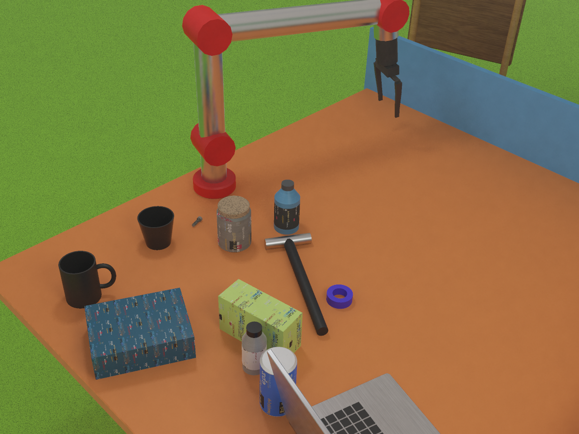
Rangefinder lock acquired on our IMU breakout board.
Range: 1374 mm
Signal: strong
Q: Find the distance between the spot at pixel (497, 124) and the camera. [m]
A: Close to 2.05 m.
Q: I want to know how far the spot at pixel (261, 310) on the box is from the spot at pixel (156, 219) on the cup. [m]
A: They're about 0.44 m apart.
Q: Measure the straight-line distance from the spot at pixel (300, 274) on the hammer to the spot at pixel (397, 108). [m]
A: Estimated: 0.63 m.
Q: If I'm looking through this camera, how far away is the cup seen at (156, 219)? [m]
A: 1.69 m from the camera.
